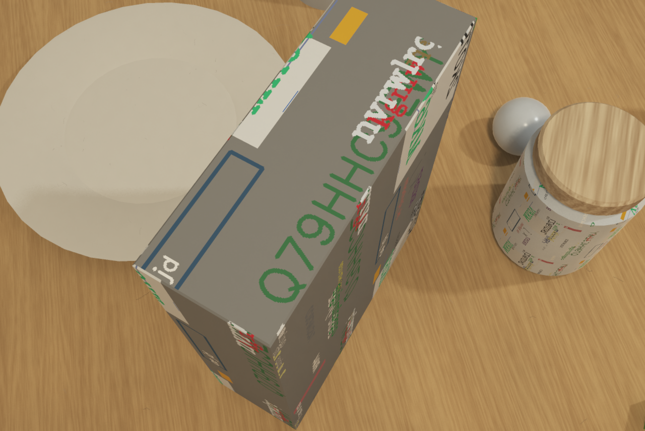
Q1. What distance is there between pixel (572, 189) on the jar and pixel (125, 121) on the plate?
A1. 33.1cm.

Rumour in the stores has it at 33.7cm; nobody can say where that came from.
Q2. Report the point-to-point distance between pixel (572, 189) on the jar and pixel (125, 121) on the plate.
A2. 33.1cm.

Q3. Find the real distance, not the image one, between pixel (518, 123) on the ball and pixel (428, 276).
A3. 12.6cm.

